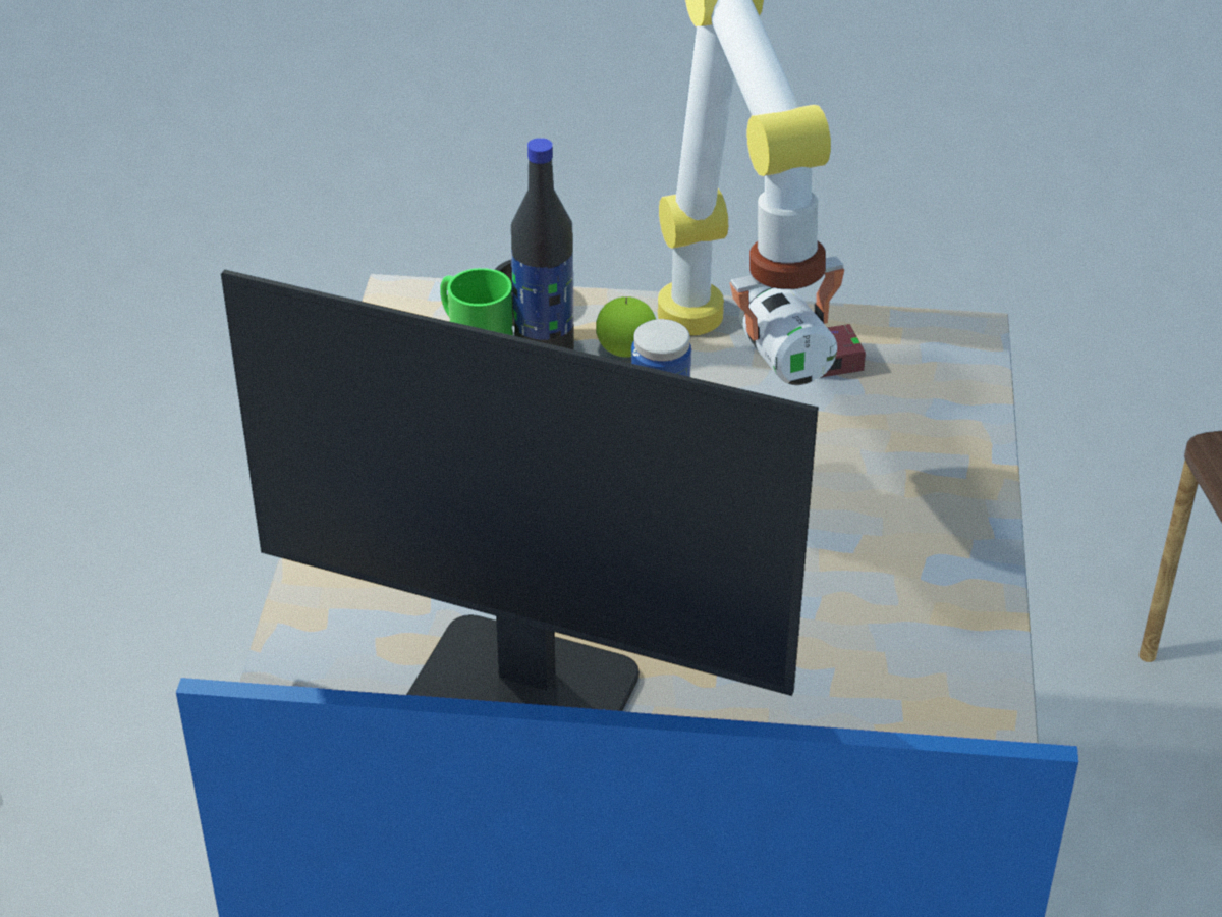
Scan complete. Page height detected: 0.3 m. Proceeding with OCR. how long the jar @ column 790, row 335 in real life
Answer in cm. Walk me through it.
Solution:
Depth ≈ 237.1 cm
Edge pixels: (752, 291), (821, 375)
Size in pixels = √((821 - 752)² + (375 - 291)²) = 109 px
Focal length ≈ 2110 px
Real size = depth × size in pixels / focal length = 237.1 × 109 / 2110 = 12.2 cm
